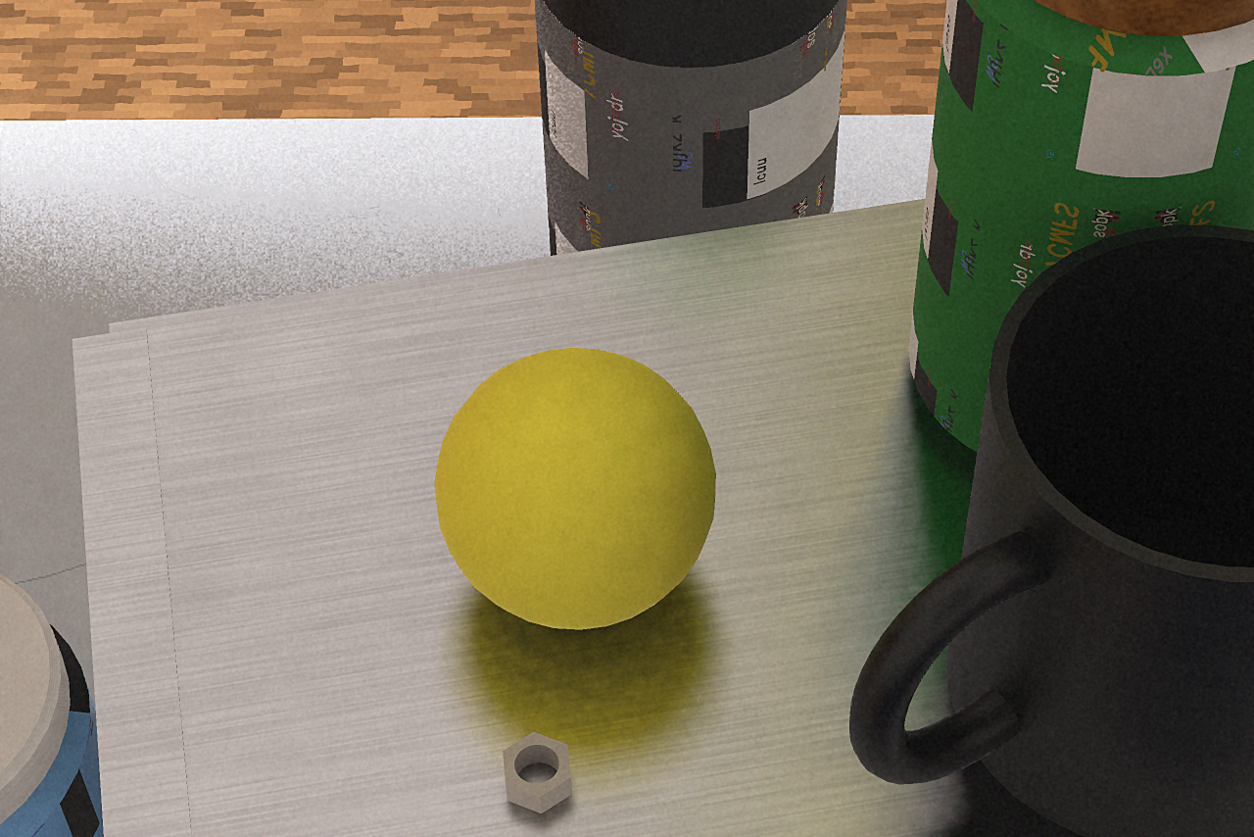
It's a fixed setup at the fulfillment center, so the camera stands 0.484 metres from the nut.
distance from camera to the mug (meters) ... 0.421
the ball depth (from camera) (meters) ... 0.465
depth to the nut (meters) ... 0.484
